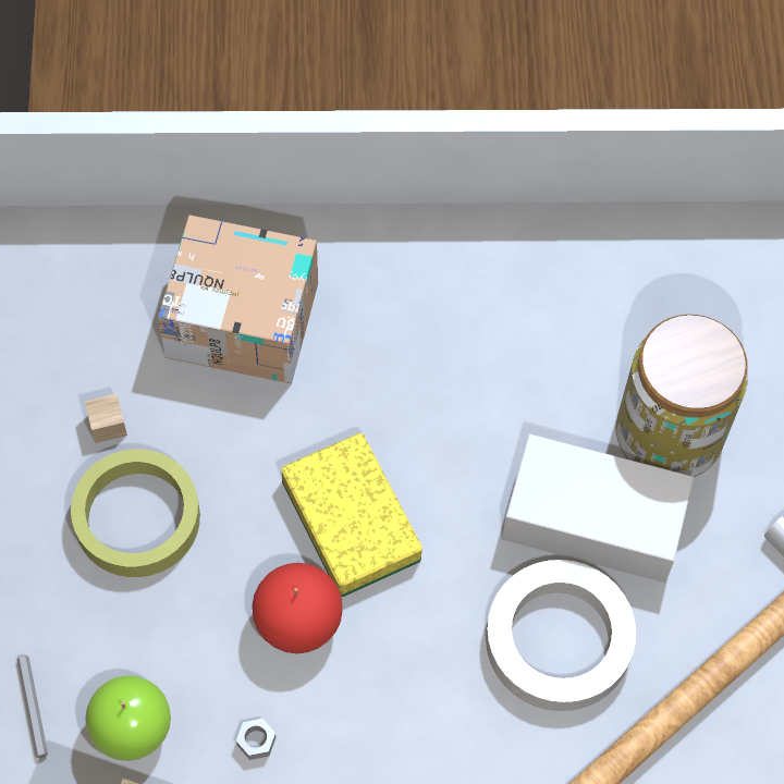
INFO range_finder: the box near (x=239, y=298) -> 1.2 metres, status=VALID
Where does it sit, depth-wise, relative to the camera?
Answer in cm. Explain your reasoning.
Distance from the camera = 120.0 cm (as stated)
So the depth is 120.0 cm.
